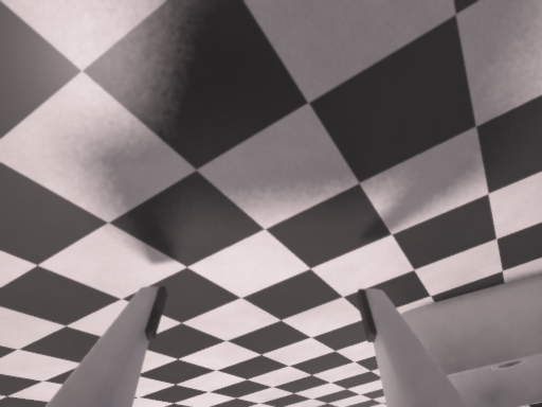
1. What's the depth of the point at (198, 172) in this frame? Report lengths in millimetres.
100 millimeters
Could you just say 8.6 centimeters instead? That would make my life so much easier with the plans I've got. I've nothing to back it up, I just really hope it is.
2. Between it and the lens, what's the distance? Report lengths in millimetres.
100 millimeters
